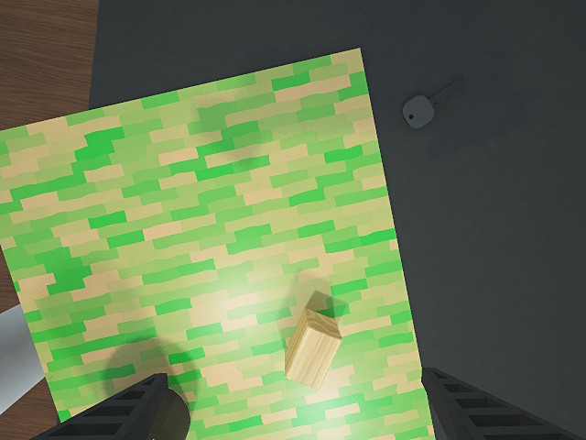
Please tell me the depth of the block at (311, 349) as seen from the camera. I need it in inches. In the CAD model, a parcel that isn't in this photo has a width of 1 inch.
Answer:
Approximately 10.7 inches
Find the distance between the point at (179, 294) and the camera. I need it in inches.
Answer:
Approximately 12 inches
